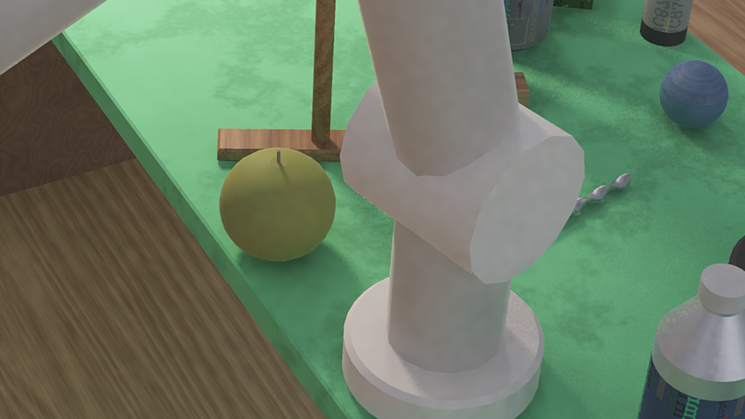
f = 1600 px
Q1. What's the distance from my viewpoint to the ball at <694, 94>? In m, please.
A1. Close to 1.3 metres.

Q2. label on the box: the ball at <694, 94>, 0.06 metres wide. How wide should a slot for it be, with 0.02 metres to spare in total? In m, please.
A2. Going by the figure you gave, it's 0.08 metres.

